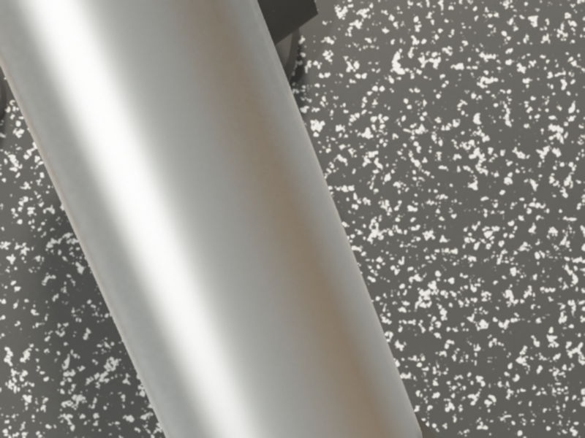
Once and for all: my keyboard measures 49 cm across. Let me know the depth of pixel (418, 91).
About 90.2 cm.
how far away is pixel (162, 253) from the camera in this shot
About 47.9 cm.
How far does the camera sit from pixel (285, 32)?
About 76.9 cm.
